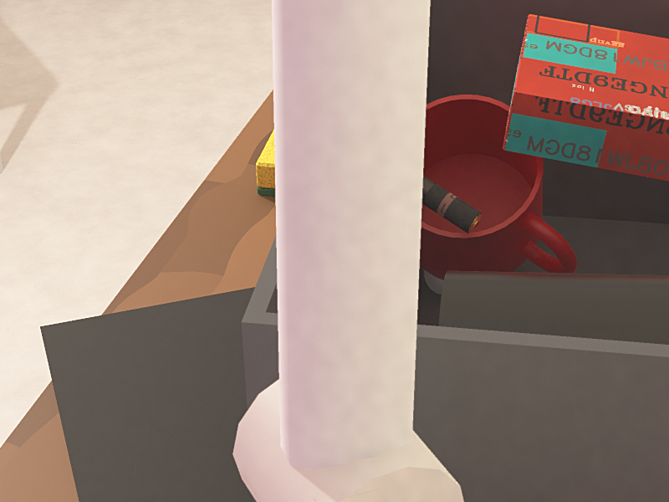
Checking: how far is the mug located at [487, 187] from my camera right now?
approx. 35.6 inches

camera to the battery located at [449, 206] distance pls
approx. 31.7 inches

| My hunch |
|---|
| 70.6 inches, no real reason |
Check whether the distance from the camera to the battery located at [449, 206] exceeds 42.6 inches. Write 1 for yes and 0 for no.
0

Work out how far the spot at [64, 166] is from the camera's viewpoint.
approx. 106.7 inches

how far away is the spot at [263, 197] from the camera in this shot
approx. 40.6 inches

